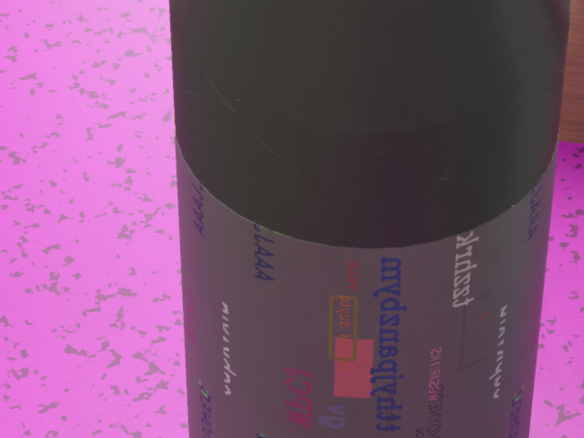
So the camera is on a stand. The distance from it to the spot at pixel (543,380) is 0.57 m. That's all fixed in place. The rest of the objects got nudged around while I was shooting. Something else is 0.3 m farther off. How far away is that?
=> 0.87 m
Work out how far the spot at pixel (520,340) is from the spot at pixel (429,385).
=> 0.02 m
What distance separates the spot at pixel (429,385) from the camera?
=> 0.44 m
